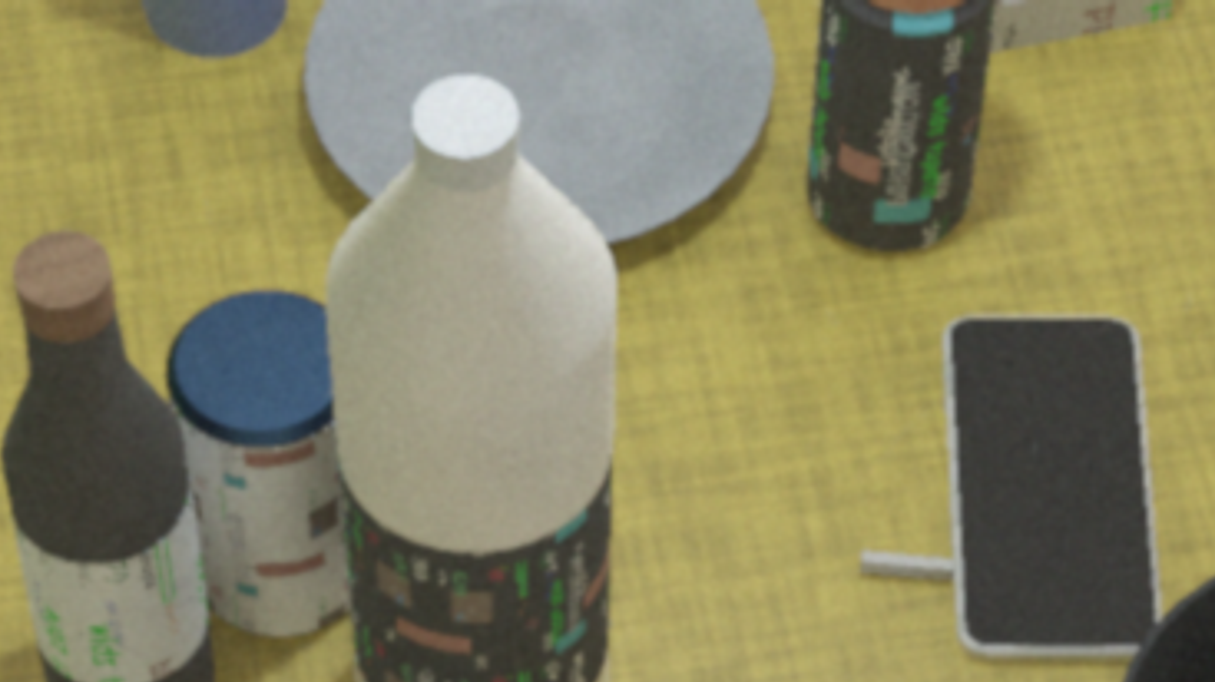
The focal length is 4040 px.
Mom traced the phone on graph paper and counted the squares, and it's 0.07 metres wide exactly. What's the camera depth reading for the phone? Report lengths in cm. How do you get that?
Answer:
Actual size ≈ 7.0 cm, as given
Endpoints: (953, 494), (1151, 484)
Size in the image = √((1151 - 953)² + (494 - 484)²) = 198 px
Depth = focal length · actual size / size in the image = 4040 · 7.0 / 198 = 142.8 cm
